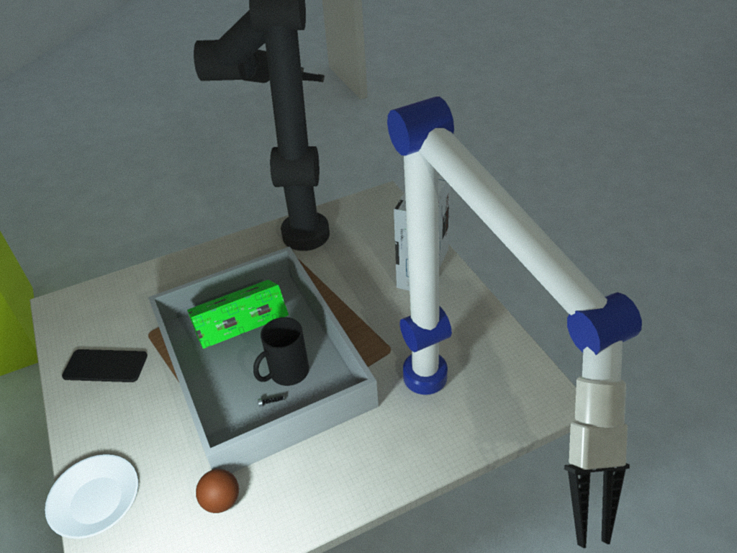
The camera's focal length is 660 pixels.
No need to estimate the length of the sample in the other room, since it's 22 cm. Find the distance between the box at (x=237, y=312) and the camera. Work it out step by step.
True span ~ 17.3 cm
Edges: (194, 329), (282, 296)
Span in pixels = sqrt((282 - 194)**2 + (329 - 296)**2) = 94 px
Distance = focal length * true span / span in pixels = 660 * 17.3 / 94 = 121.5 cm
